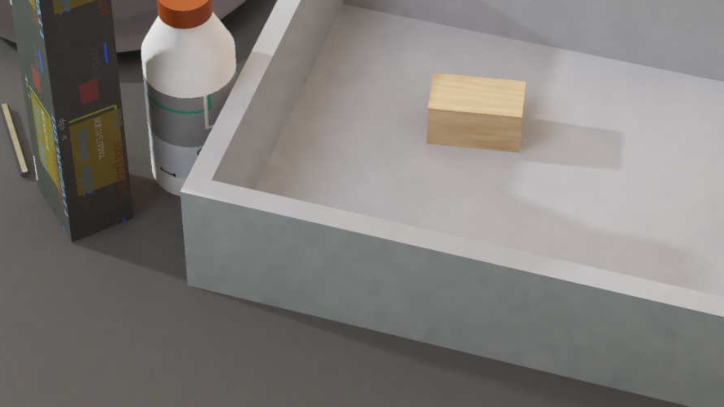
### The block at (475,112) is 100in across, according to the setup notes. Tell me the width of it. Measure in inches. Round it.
I think there's been a mix-up: it looks like 2in, not 100in.

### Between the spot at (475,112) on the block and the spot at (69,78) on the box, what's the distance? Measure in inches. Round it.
10in

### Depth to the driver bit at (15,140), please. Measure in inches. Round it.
48in

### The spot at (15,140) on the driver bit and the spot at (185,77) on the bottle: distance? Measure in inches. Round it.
6in

